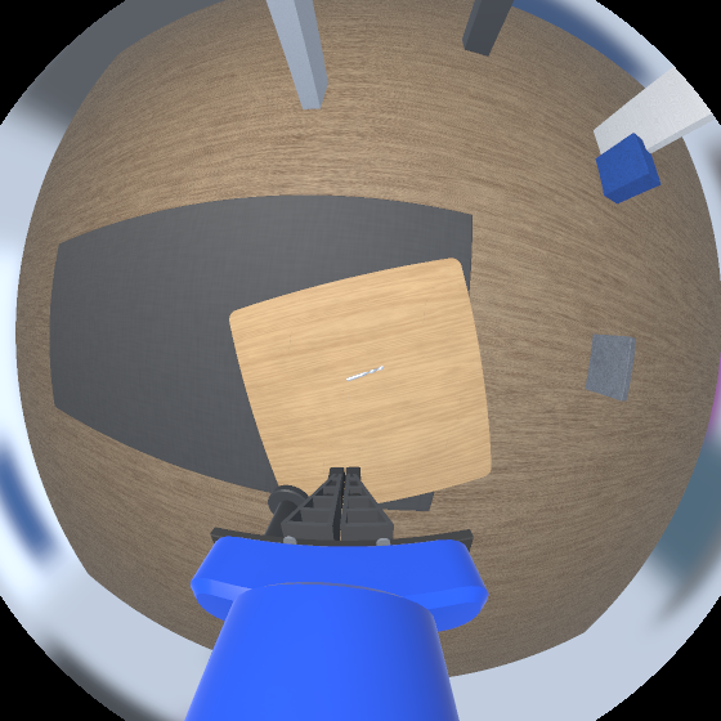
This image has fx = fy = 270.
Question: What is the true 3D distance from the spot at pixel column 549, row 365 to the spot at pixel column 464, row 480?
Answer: ~1074 mm

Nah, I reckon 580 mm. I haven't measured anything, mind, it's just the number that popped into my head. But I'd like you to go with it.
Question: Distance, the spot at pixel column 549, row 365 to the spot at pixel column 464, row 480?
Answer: ~1074 mm

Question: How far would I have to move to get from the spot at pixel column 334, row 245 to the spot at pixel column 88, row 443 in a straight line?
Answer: ~2605 mm

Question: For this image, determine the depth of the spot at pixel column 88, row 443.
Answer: ~1344 mm

